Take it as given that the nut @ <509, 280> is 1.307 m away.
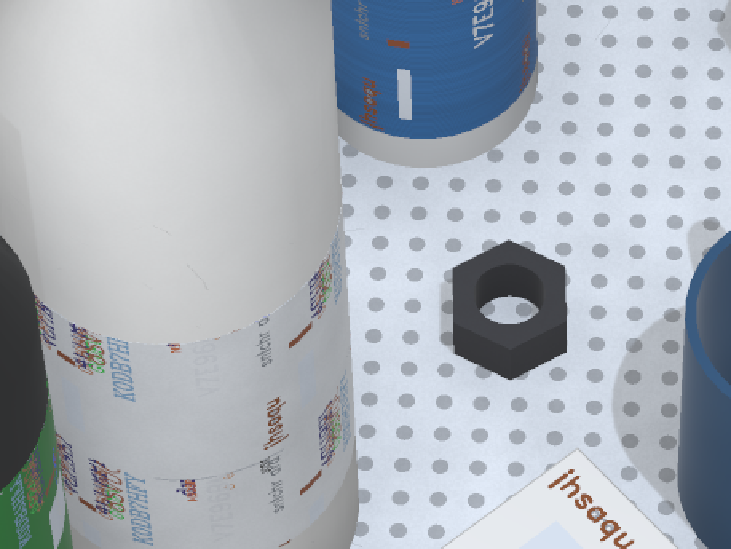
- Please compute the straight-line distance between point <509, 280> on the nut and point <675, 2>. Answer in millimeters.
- 105 mm
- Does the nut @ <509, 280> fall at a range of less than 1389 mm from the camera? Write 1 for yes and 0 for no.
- 1
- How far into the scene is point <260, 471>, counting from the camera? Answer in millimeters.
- 1199 mm
